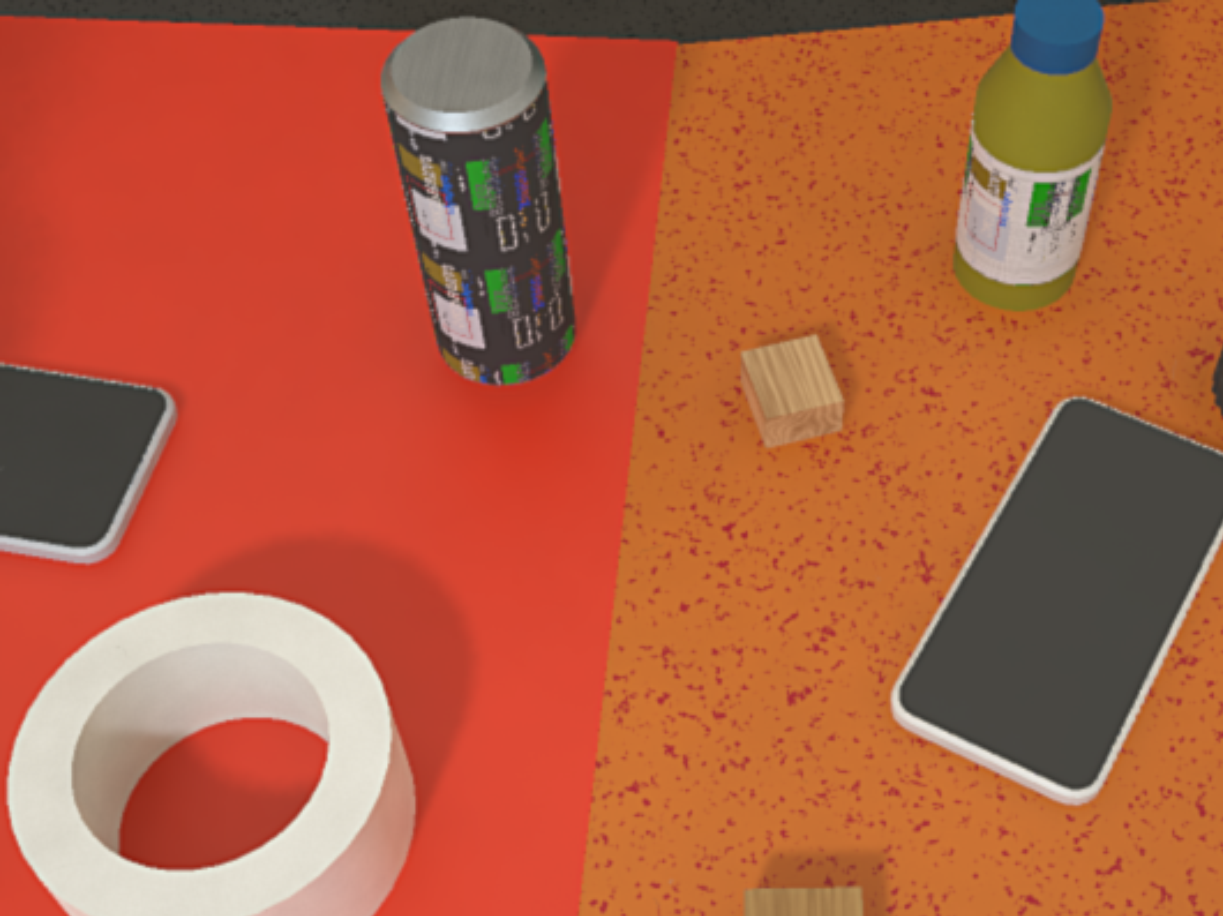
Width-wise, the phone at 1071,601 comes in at 73 mm.
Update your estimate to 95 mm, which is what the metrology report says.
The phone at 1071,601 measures 95 mm across.
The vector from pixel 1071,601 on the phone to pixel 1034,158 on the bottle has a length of 202 mm.
